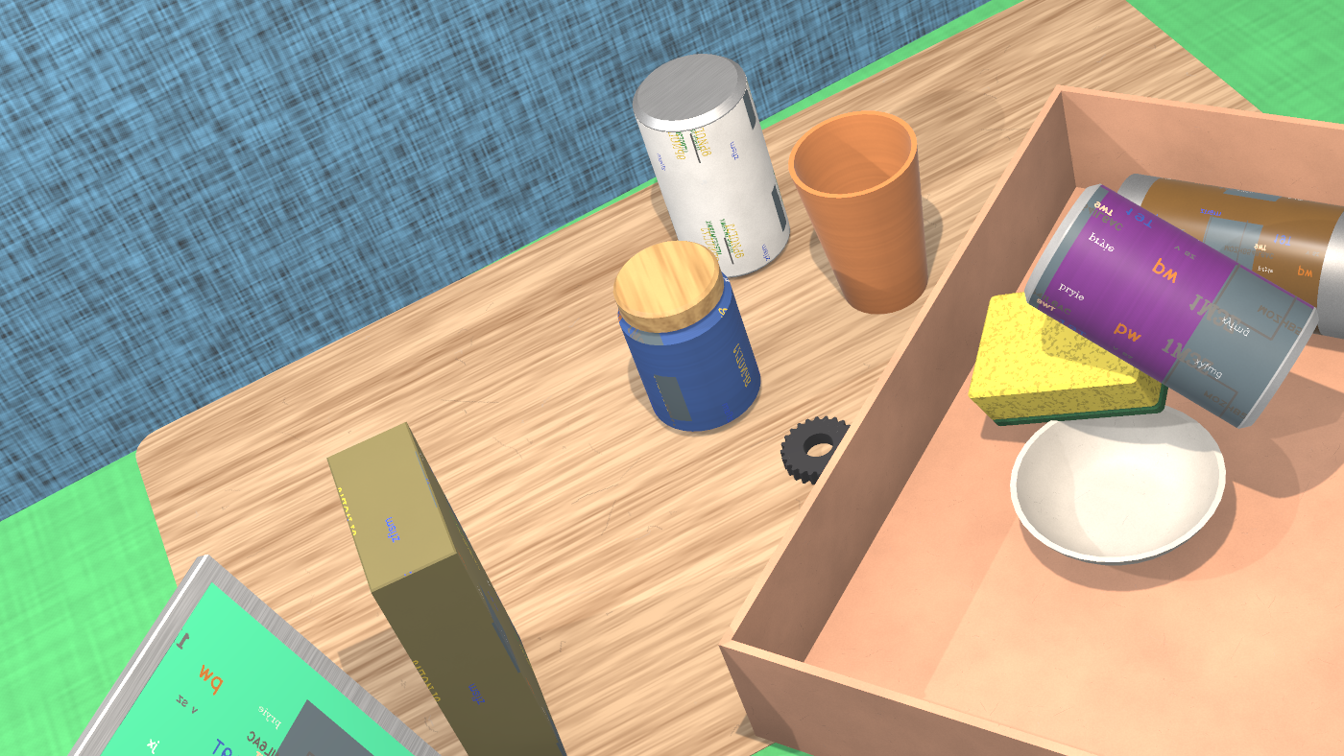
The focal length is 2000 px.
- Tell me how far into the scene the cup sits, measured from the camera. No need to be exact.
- I'd estimate 42 inches.
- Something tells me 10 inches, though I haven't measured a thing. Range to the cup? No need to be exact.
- Looks like 42 inches.
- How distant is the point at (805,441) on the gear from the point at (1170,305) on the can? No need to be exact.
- The distance is about 9 inches.
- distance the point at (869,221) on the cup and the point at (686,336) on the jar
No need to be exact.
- Looks like 5 inches.
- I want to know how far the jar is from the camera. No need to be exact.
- Depth: 41 inches.
